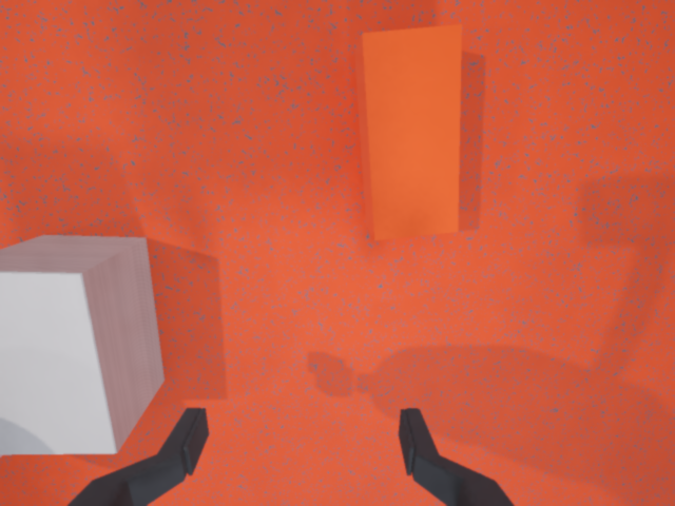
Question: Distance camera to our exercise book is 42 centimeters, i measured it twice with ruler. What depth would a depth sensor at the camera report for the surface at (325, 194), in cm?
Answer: 17.4 cm

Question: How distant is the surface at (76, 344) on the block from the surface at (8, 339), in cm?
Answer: 2.5 cm

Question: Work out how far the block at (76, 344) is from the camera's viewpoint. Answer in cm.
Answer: 13.6 cm

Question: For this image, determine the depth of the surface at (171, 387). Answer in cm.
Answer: 20.4 cm

